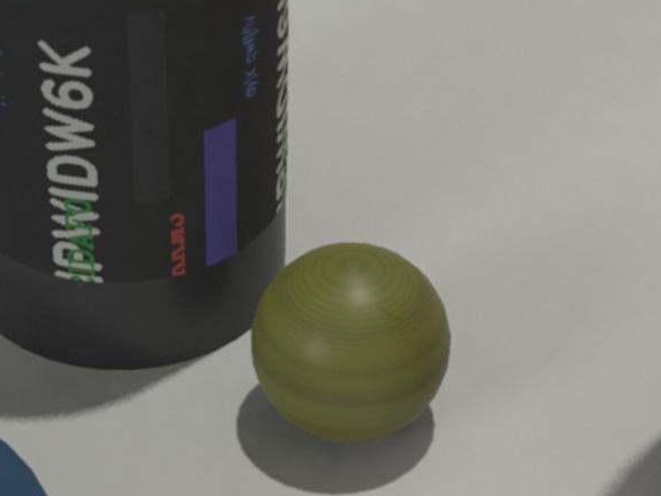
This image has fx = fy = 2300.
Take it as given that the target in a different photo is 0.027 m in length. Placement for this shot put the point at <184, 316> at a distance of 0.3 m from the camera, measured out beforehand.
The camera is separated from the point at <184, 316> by 0.3 m.
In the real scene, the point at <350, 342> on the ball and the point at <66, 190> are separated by 0.04 m, point to point.
